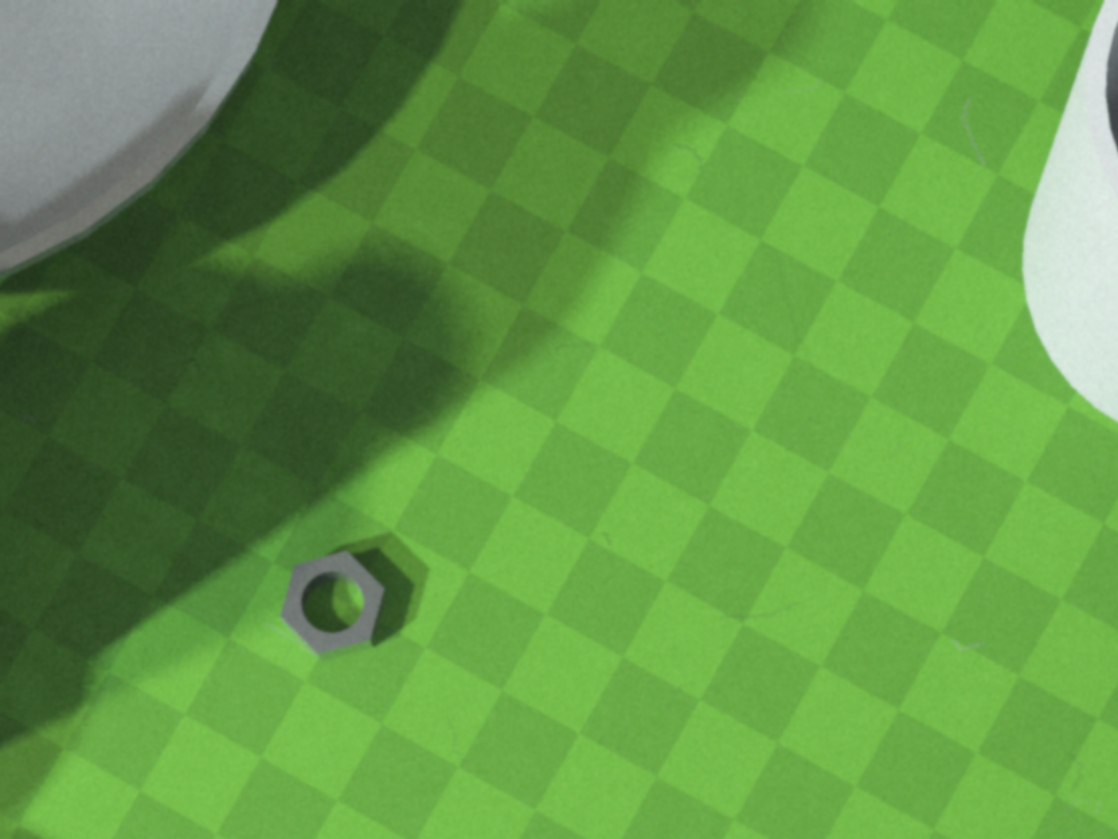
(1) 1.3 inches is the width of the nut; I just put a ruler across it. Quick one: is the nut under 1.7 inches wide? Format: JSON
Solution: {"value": true}
